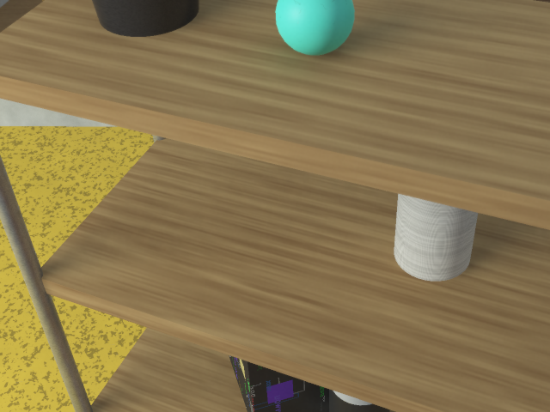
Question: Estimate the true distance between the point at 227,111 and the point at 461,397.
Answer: About 0.207 m

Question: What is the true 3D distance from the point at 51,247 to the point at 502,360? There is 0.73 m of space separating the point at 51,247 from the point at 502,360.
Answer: 0.73 m

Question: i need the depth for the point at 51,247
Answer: About 1.036 m

